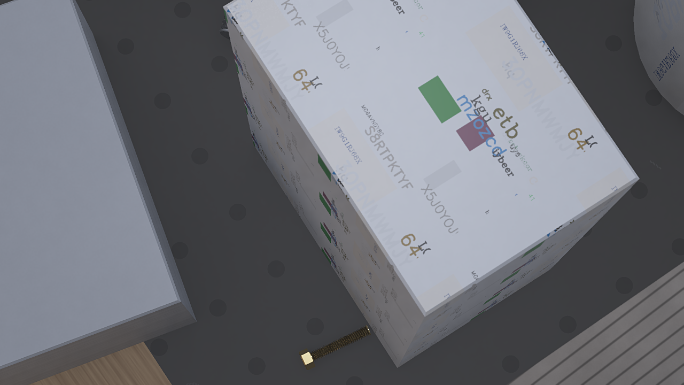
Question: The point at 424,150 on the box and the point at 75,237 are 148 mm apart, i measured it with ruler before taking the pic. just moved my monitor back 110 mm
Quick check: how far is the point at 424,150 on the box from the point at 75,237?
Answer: 148 mm

